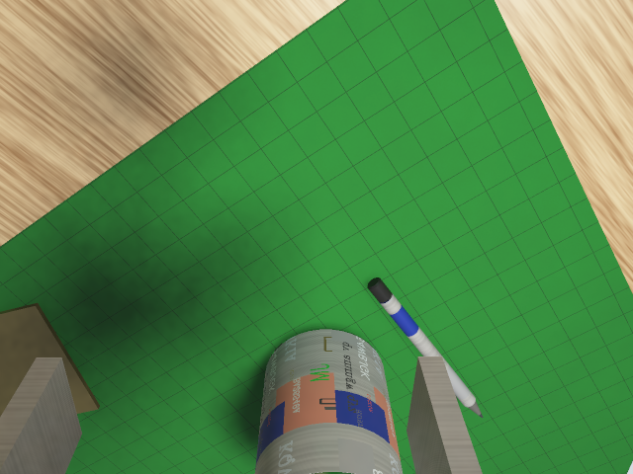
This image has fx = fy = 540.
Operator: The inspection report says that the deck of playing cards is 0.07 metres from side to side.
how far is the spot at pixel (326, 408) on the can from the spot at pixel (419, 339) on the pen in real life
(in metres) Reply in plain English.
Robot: Straight line: 0.08 metres.
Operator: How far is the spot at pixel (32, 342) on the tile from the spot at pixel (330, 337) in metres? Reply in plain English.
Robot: I get 0.18 metres.
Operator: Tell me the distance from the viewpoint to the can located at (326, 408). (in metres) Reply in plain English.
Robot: About 0.27 metres from the camera.
